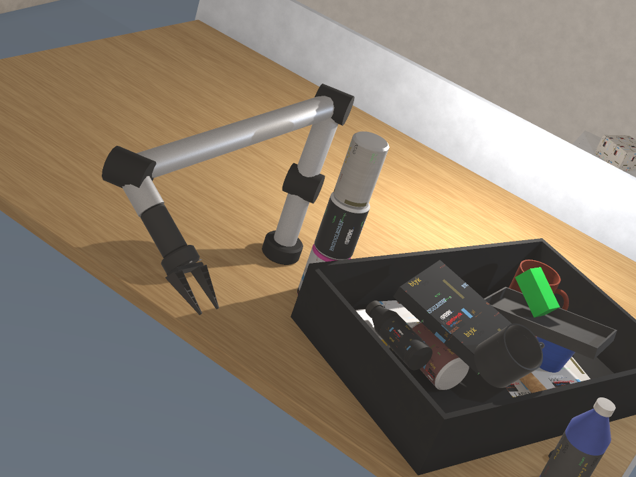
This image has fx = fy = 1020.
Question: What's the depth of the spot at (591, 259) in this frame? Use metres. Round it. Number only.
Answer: 2.4

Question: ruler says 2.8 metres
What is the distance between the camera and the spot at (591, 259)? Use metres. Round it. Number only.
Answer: 2.8

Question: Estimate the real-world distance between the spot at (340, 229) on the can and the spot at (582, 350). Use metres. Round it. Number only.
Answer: 0.6

